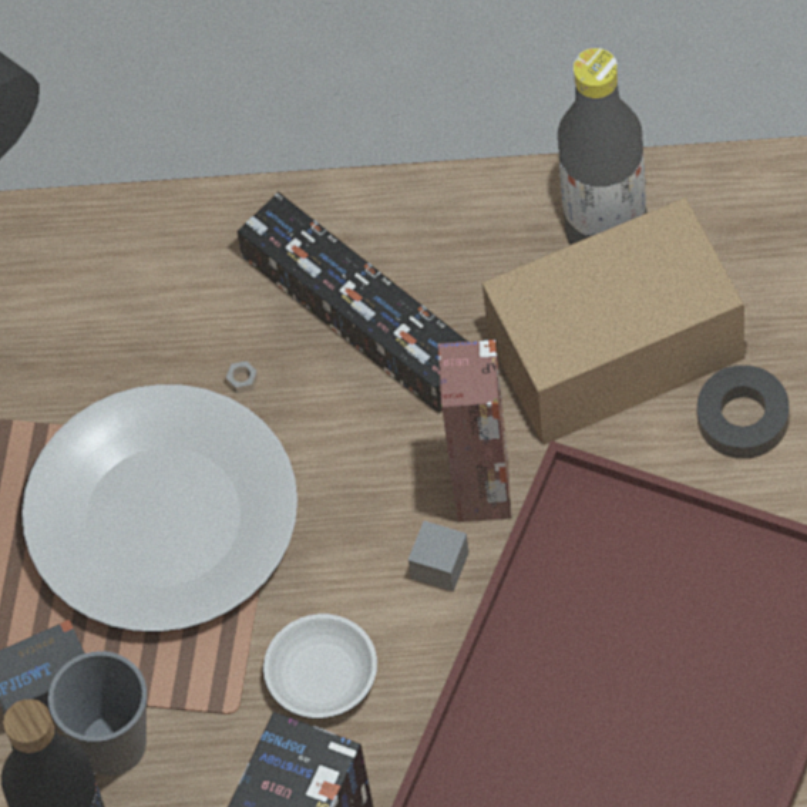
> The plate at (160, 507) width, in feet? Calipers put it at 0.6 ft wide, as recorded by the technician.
0.6 ft.
